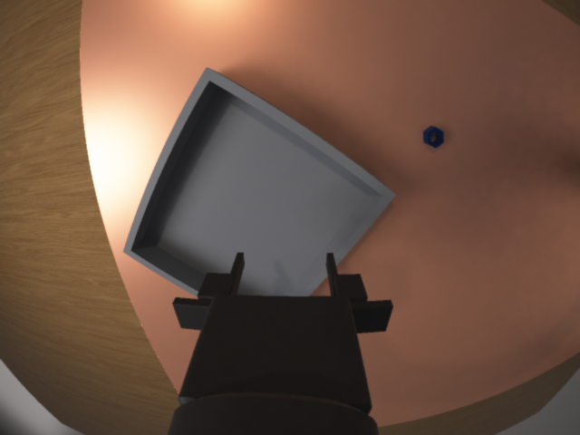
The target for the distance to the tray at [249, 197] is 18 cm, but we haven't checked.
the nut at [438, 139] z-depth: 20 cm
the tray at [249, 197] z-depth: 22 cm
